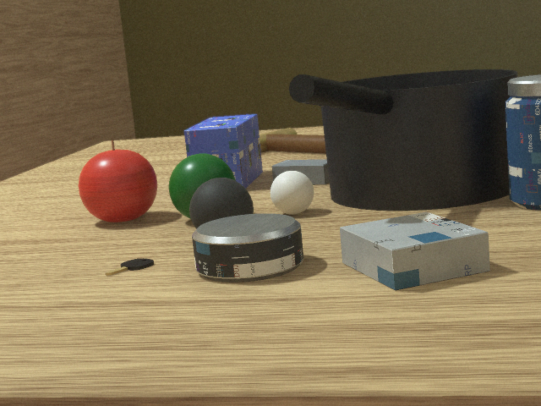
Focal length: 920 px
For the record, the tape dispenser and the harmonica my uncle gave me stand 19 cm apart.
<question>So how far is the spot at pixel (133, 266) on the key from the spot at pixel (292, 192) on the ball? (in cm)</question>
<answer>Around 19.5 cm</answer>
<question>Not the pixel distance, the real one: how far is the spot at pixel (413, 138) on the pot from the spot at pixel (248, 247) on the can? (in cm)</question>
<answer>Around 25 cm</answer>
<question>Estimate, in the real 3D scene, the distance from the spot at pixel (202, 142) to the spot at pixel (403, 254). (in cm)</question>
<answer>Around 46.4 cm</answer>
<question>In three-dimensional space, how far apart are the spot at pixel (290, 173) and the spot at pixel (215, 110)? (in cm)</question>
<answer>Around 333.9 cm</answer>
